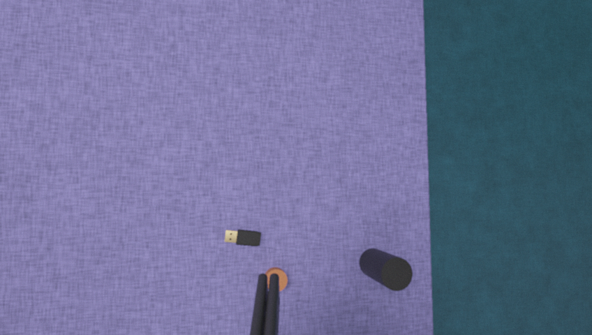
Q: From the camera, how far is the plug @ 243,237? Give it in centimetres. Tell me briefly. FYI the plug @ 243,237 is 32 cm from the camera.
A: Using the given value, 32 centimeters.
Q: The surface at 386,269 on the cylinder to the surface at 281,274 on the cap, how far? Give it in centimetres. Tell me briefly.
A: 8.6 centimeters
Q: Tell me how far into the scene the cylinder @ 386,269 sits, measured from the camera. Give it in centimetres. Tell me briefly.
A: The depth is 29.1 centimeters.
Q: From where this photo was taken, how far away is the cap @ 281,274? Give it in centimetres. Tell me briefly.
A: 31.8 centimeters from the camera.
